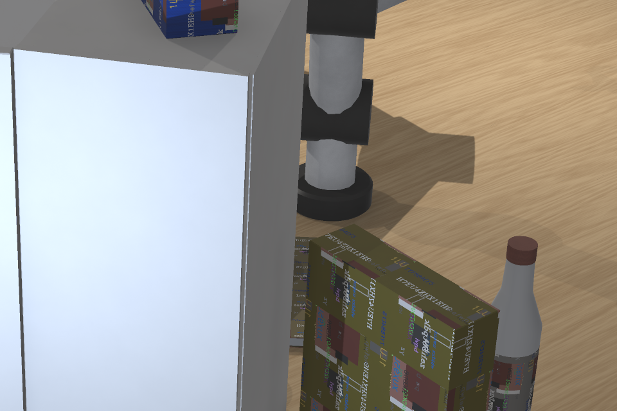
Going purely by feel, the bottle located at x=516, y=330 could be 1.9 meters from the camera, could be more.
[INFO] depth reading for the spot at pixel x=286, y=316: 1.72 meters
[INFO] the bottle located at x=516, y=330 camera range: 1.7 meters
